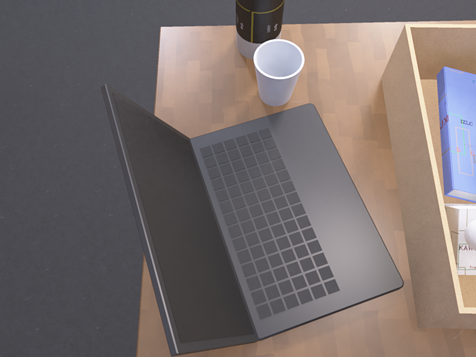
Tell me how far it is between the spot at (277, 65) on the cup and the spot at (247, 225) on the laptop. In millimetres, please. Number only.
267
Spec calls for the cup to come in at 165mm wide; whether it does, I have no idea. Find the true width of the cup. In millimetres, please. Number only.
71
